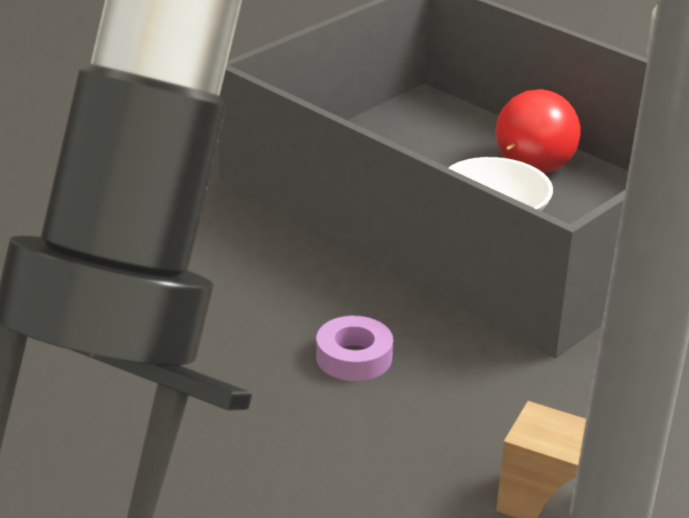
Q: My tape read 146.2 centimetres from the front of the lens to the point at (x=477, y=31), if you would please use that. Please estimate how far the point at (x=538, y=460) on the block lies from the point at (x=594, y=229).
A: 22.4 centimetres.
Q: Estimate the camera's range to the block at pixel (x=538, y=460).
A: 95.9 centimetres.
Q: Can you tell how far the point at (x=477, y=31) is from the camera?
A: 146.2 centimetres.
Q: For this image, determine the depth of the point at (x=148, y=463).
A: 46.5 centimetres.
